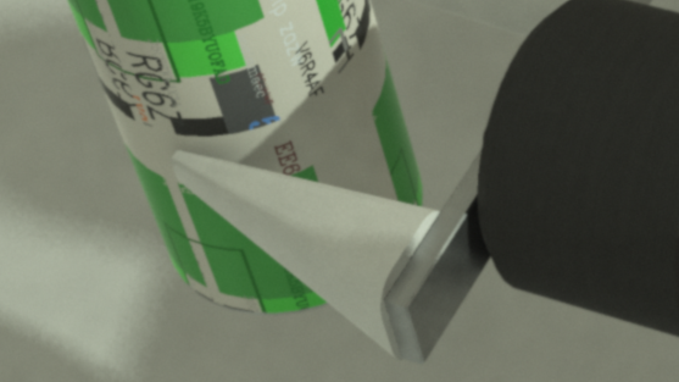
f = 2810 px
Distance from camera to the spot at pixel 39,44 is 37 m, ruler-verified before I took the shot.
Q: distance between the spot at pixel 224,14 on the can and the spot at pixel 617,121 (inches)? Approximately 4 inches
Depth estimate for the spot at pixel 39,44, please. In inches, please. 37 m can't be right. It looks like about 37 inches.
